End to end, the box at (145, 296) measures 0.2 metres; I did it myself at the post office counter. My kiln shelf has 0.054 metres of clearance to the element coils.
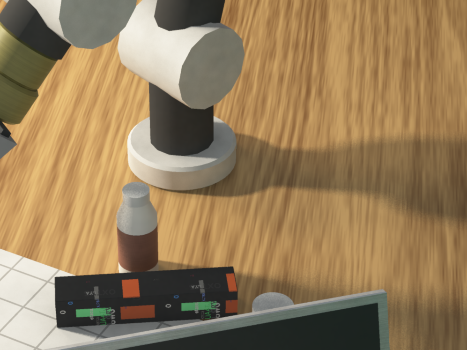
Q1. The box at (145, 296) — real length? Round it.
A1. 0.2 metres.

